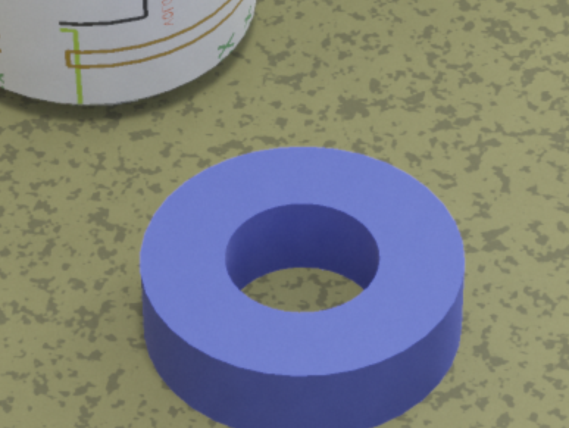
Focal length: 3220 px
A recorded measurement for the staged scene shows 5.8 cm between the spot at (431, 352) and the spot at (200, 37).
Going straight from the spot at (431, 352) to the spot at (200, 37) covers 5.8 cm.
